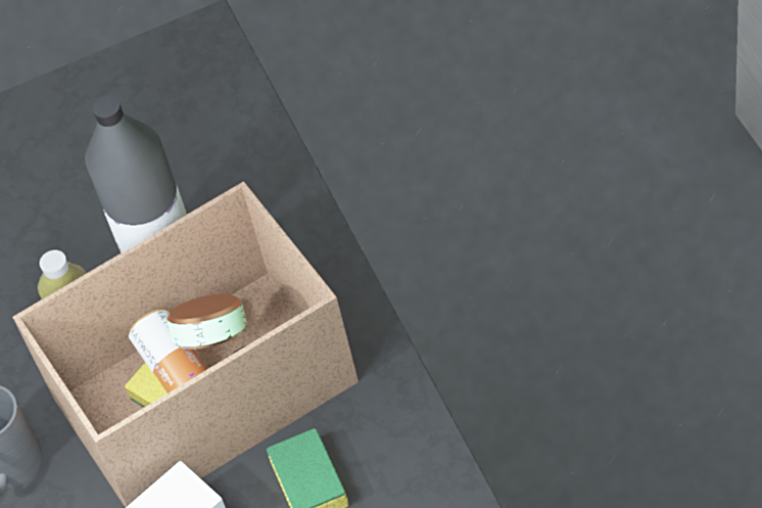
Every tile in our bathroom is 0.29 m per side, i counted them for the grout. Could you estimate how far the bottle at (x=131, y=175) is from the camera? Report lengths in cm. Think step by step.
Actual size ≈ 8.5 cm
Endpoints: (93, 182), (165, 153)
Apparent size = √((165 - 93)² + (182 - 153)²) = 78 px
Focal length ≈ 2000 px
Distance from the camera = focal length × actual size / apparent size = 2000 × 8.5 / 78 = 217.9 cm
